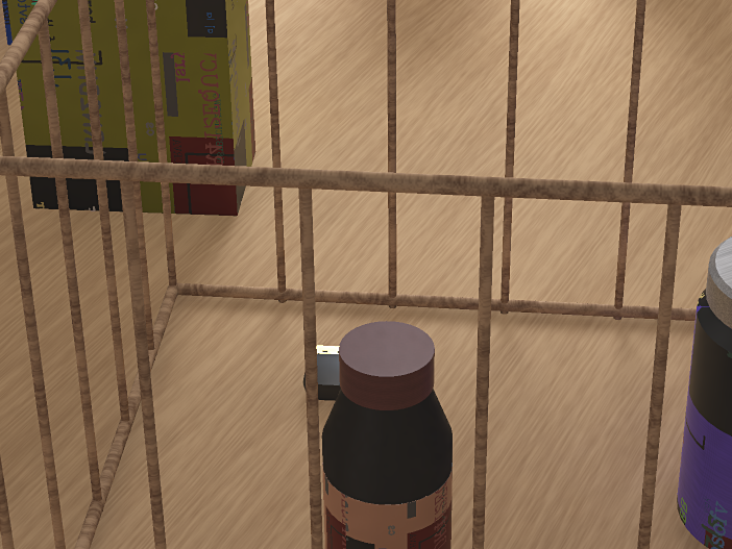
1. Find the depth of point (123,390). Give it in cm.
71.1
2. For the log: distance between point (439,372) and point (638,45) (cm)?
15.6
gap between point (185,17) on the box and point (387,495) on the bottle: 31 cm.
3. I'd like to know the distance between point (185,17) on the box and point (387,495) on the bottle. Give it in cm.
31
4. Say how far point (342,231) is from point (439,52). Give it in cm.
19.7
